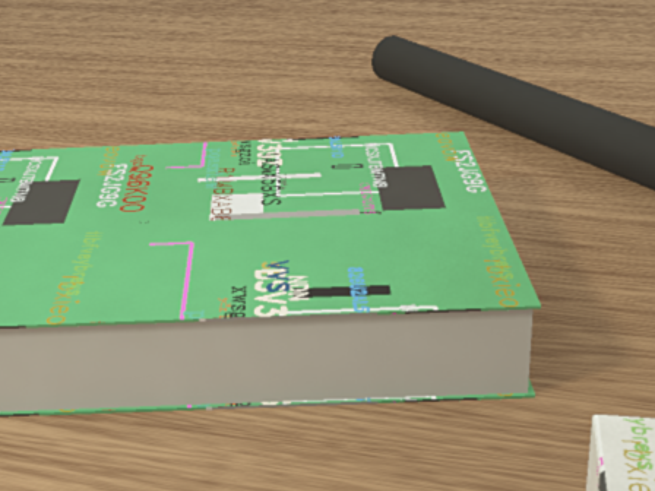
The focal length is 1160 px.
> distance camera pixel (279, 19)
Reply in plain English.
Depth: 75.3cm.
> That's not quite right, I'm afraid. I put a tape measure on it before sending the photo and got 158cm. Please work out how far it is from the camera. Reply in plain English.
The camera is 158cm from pixel (279, 19).
